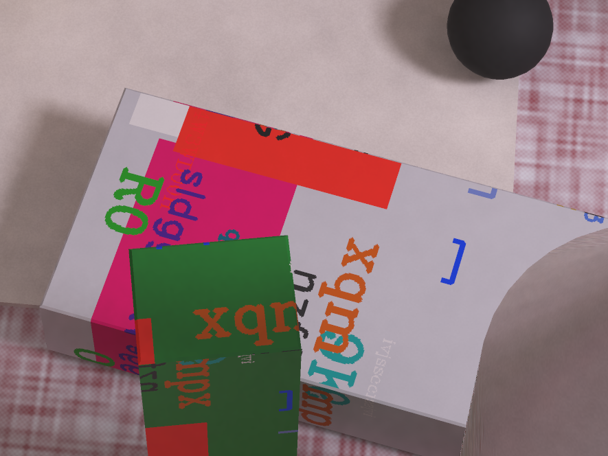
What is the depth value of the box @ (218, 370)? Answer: approx. 62.5 cm
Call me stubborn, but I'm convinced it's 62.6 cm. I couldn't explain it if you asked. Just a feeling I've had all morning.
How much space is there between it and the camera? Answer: approx. 62.5 cm
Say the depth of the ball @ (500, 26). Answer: approx. 83.9 cm
